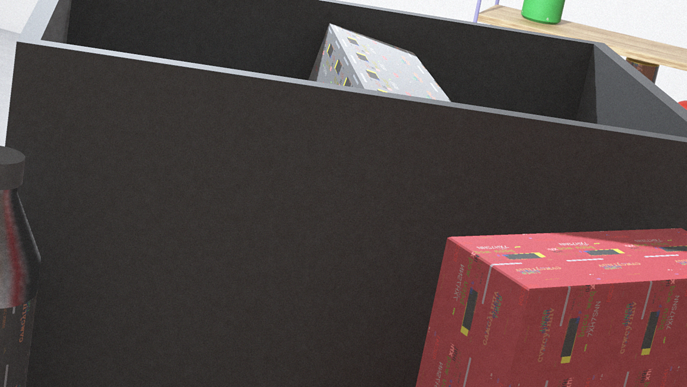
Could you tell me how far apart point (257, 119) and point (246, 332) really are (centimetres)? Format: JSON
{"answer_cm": 11.9}
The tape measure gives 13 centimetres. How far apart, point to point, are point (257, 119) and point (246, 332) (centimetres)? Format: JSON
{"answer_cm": 13}
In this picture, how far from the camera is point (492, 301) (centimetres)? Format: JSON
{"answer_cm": 70.7}
